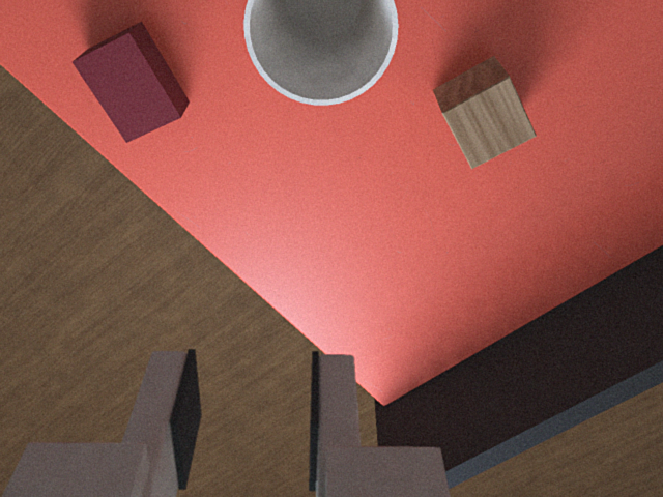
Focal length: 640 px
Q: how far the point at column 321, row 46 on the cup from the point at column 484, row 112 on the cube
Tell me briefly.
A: Approximately 4.6 inches.
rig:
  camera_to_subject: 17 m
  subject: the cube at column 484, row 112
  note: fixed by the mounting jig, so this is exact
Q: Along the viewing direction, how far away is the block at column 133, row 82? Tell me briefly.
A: Somewhere near 16.8 inches.
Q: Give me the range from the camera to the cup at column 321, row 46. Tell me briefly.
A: About 16.7 inches from the camera.
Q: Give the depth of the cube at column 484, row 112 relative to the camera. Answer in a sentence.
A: That 17 m doesn't fit this picture. I'd estimate 16.6 inches.
